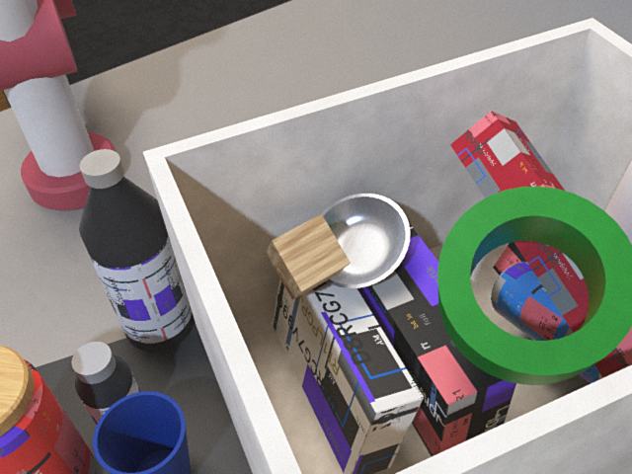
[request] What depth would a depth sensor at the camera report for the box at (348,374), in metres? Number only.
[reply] 0.489
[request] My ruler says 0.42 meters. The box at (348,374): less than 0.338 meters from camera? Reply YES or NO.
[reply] NO
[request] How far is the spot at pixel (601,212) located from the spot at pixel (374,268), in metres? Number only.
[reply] 0.165
